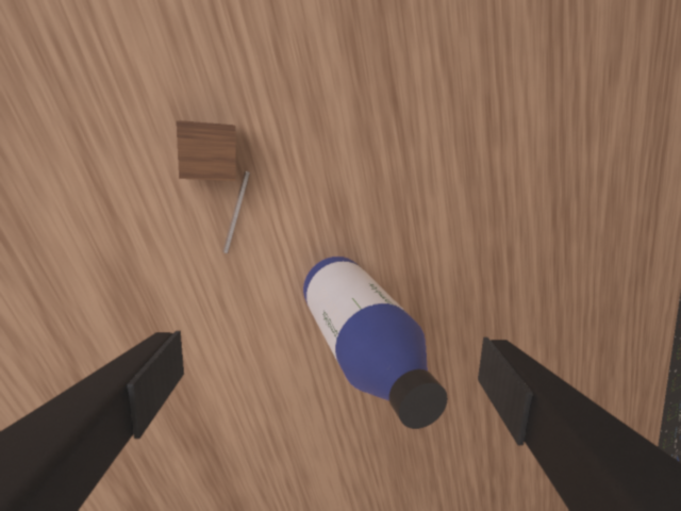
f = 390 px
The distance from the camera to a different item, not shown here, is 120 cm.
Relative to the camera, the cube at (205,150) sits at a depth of 26.3 cm.
